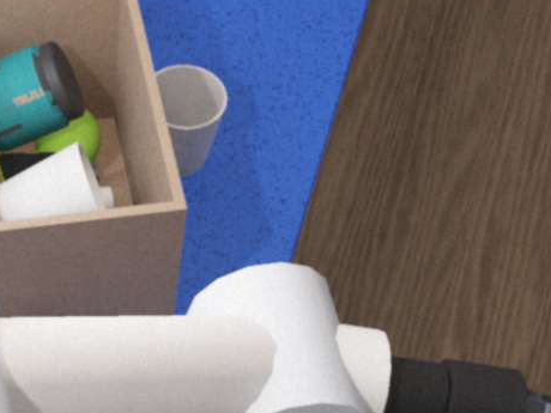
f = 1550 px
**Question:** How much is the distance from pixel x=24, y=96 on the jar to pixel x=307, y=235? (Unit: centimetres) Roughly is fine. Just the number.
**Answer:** 107

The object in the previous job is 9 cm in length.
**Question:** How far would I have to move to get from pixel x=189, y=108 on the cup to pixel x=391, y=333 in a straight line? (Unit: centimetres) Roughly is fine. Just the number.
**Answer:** 85

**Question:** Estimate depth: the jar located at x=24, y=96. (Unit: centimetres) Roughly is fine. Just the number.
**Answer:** 152

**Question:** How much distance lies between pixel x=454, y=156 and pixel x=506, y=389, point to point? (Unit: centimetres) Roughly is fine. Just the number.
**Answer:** 158

